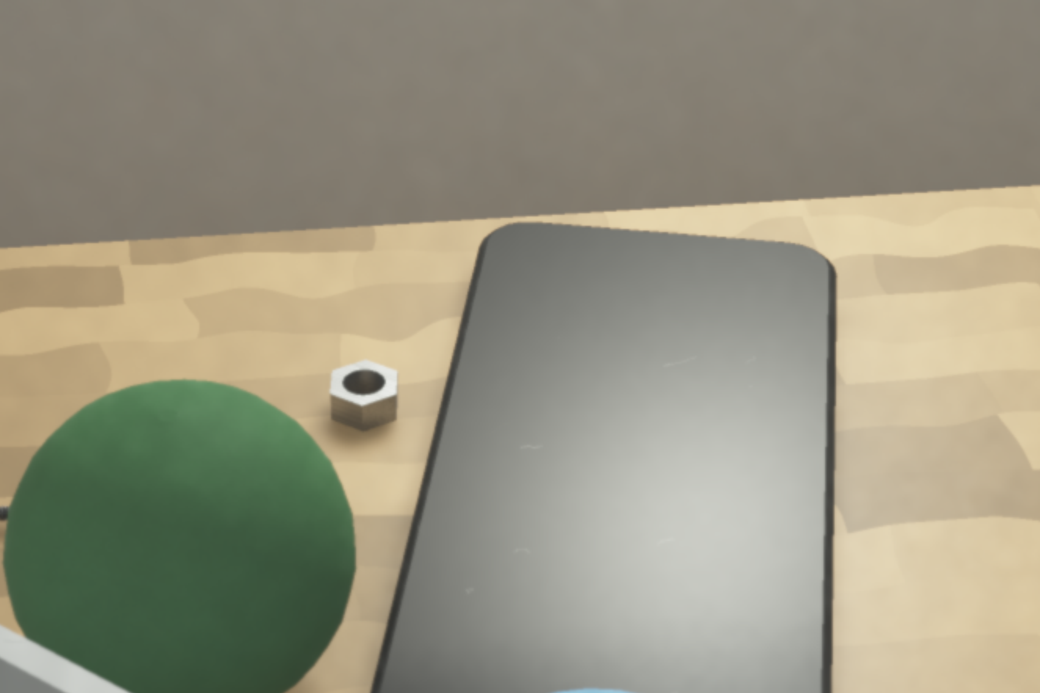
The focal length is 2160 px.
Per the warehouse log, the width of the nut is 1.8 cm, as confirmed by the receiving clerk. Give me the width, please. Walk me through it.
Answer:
Actual size = 1.8 cm (given)
There's nothing to calculate: the width is 1.8 cm.
